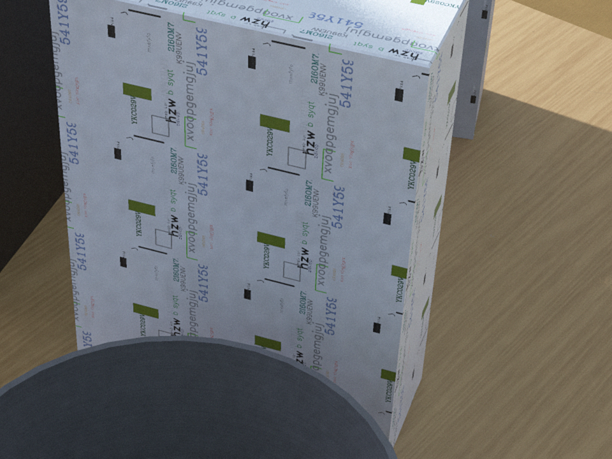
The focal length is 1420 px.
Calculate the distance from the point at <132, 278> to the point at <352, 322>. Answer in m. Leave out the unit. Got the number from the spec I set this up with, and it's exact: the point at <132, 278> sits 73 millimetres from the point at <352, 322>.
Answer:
0.073
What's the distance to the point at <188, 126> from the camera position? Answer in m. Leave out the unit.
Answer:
0.408
